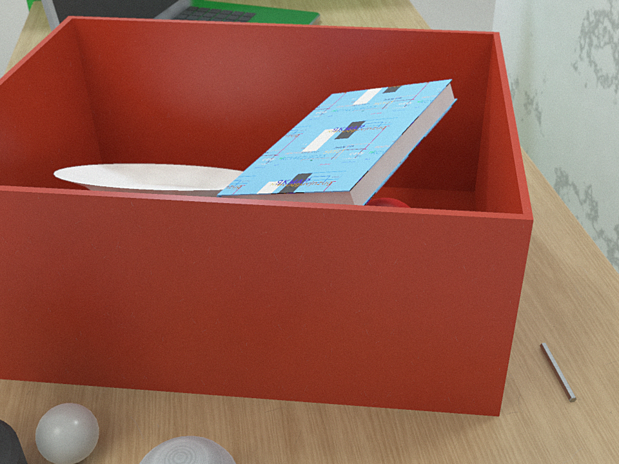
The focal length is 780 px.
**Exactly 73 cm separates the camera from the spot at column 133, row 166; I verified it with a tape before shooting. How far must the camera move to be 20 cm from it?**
53 cm

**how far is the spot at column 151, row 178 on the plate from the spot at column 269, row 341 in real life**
about 24.8 cm

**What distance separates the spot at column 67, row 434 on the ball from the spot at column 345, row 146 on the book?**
about 27.2 cm

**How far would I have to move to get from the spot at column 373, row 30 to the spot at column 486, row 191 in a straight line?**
about 17.9 cm

